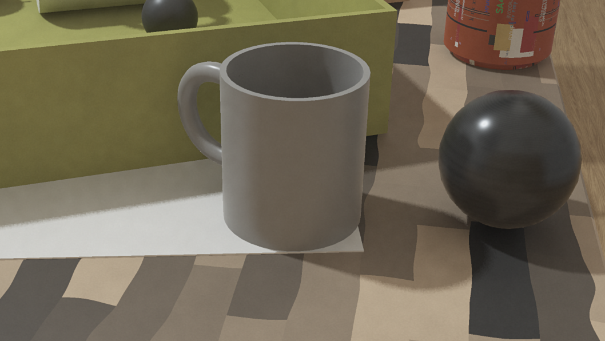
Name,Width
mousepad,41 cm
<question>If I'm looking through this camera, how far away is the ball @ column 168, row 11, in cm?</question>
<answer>Approx. 60 cm.</answer>
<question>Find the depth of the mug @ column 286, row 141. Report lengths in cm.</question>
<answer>Approx. 38 cm.</answer>
